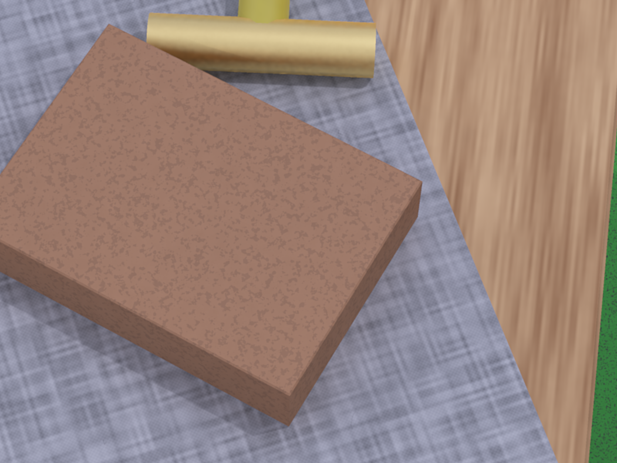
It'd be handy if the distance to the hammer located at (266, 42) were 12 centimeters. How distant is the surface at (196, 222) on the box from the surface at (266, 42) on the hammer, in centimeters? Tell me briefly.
~10.9cm
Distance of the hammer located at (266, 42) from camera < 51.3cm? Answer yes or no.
No
